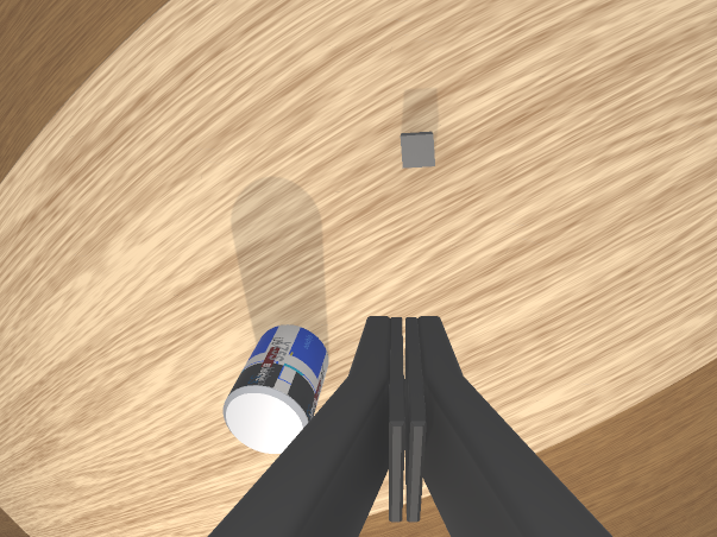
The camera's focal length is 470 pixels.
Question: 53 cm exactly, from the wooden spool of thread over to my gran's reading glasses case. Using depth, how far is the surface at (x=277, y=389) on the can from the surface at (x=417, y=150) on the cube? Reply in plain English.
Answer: Between the surface at (x=277, y=389) on the can and the surface at (x=417, y=150) on the cube, the distance is 21.5 cm.

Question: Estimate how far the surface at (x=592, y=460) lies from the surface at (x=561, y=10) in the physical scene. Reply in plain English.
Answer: The segment joining the surface at (x=561, y=10) and the surface at (x=592, y=460) has a length of 135.2 cm.

